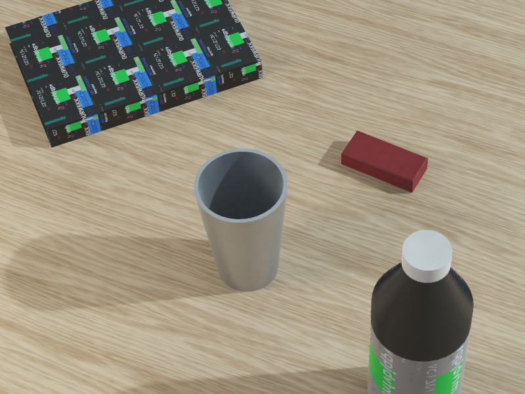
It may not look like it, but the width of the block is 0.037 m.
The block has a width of 0.037 m.
